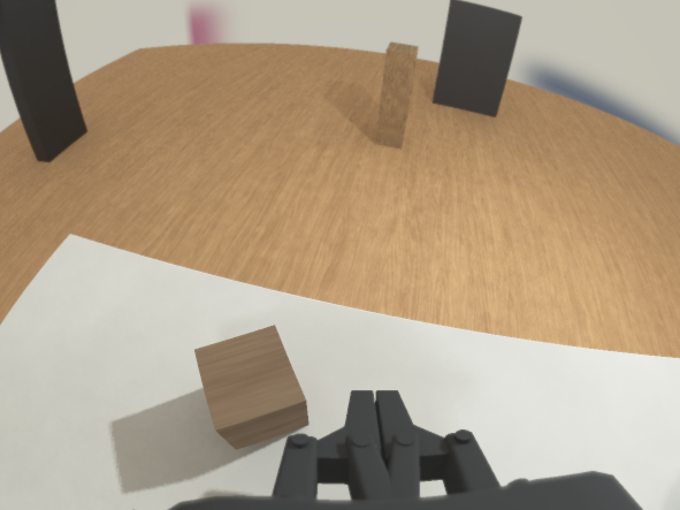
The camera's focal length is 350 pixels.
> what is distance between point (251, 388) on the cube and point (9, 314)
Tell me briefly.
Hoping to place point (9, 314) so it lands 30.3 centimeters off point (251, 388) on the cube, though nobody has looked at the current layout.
Measured point to point, point (251, 388) on the cube and point (9, 314) are 18.2 centimeters apart.
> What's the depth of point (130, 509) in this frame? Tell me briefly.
Measured from the camera, point (130, 509) is 9.8 centimeters away.
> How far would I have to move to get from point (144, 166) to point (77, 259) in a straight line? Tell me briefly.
The vector from point (144, 166) to point (77, 259) has a length of 204.7 centimeters.
